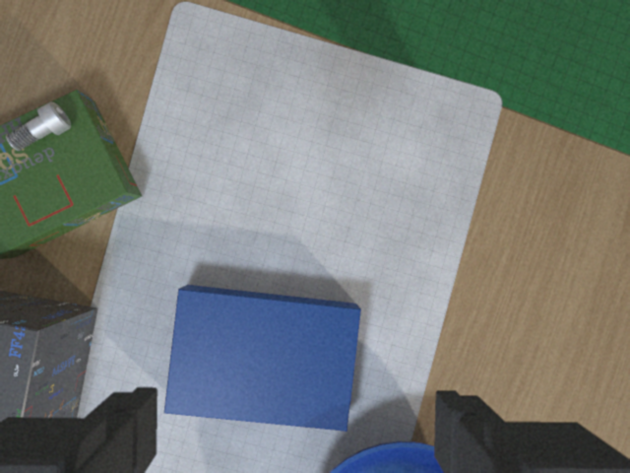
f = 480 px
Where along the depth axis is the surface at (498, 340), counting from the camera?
0.36 metres
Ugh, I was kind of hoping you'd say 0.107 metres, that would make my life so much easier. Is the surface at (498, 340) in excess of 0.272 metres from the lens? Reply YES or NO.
YES
